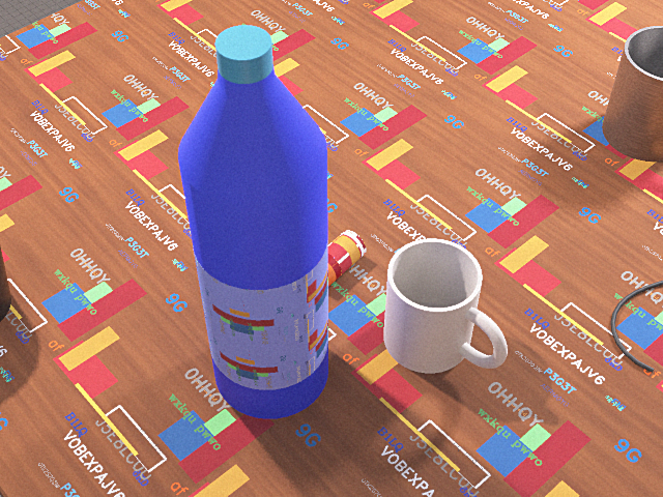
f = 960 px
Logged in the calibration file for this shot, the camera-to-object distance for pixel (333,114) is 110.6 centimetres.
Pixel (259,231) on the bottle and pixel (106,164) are 44.9 centimetres apart.
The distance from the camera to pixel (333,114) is 110.6 centimetres.
